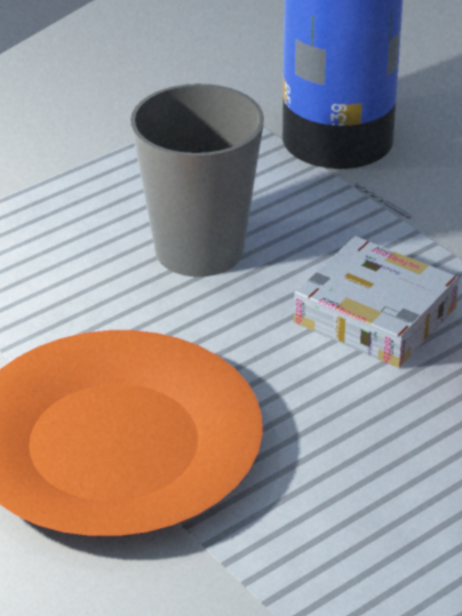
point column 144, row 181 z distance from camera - 114.4 cm
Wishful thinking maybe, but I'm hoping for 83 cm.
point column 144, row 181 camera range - 114.4 cm
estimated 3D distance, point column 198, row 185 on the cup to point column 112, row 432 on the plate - 18.2 cm
